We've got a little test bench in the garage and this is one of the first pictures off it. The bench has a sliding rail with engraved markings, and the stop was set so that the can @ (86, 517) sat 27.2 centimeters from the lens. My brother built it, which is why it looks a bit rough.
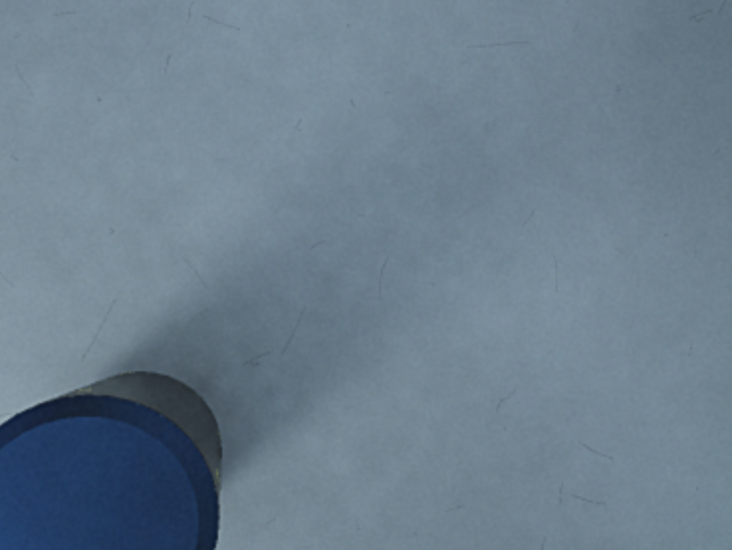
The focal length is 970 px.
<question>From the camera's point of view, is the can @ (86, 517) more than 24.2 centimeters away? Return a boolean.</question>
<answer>true</answer>
